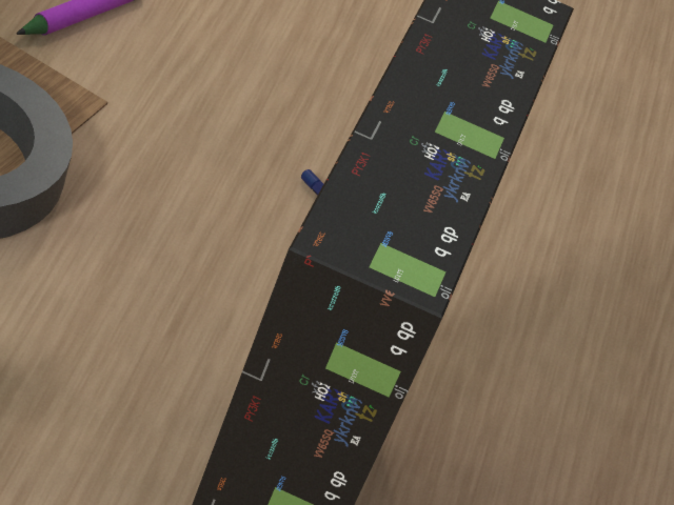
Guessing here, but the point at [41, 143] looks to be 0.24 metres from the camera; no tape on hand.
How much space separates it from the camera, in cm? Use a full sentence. The range from the camera to the point at [41, 143] is 98.7cm.
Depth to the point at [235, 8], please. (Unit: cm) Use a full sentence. The z-distance from the camera to the point at [235, 8] is 115.6cm.
